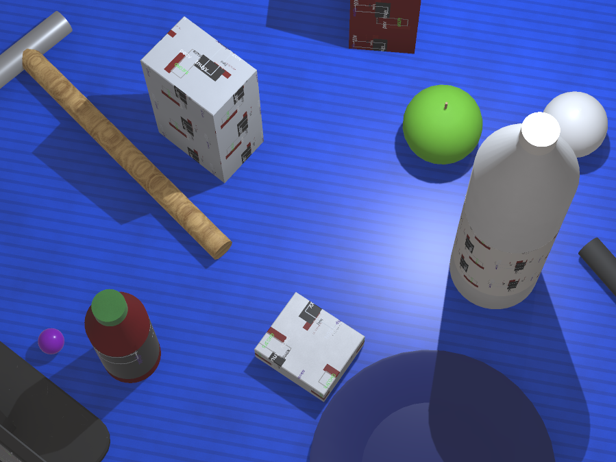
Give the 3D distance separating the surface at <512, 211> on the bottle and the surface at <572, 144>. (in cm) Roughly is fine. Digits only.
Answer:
26
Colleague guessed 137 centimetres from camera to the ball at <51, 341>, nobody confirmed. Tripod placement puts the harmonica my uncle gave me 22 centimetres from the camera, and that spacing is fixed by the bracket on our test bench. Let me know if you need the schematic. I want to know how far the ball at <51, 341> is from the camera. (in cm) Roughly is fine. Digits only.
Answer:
128
